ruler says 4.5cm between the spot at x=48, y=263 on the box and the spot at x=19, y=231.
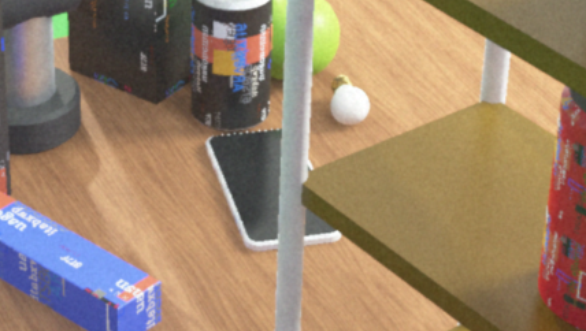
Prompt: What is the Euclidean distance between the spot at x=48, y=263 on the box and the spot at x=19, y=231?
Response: Straight line: 4.5cm.

